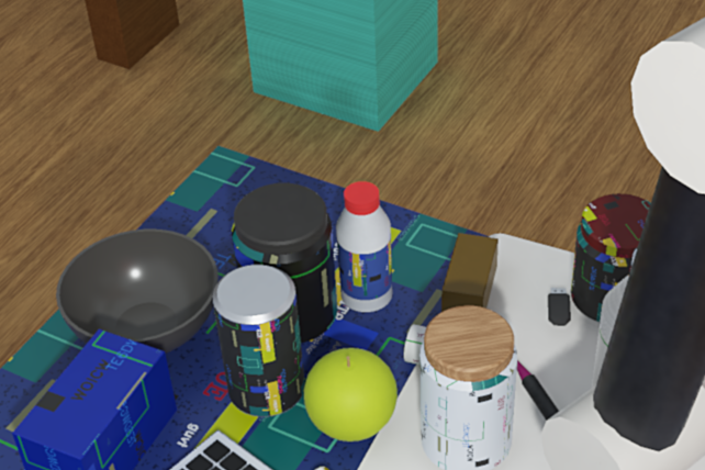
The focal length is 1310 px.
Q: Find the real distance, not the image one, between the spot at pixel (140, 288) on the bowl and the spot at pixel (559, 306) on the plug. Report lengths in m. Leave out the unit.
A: 0.385
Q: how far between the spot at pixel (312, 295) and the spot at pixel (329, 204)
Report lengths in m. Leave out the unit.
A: 0.194
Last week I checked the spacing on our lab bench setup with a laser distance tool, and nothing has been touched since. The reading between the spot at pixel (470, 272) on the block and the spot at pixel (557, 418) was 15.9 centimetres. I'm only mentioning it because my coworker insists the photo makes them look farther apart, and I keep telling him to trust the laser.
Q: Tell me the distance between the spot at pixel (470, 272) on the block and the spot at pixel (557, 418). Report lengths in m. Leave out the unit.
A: 0.159
